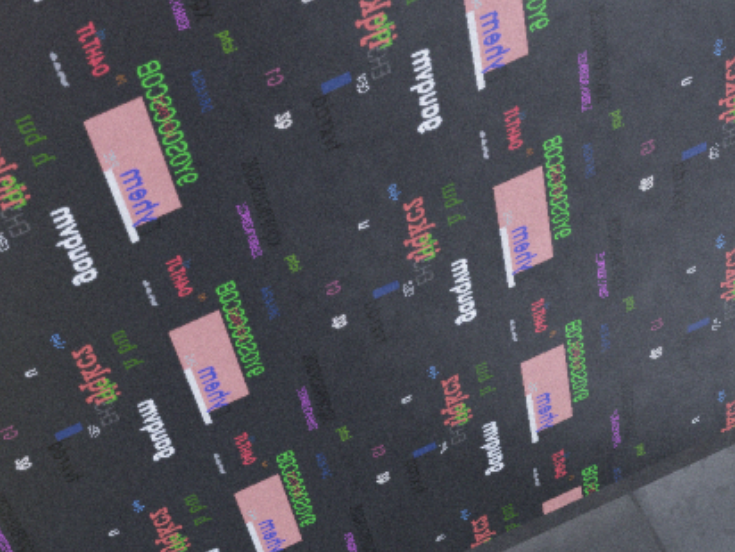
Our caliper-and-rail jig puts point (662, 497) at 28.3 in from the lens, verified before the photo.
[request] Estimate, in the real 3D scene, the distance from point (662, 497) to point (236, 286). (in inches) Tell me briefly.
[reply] Straight line: 11.3 in.
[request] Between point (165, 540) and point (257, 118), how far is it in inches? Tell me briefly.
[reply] 5.6 in
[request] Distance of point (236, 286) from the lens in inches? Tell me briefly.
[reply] Depth: 18.4 in.
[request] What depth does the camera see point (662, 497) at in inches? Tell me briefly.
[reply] According to the information above, 28.3 in.
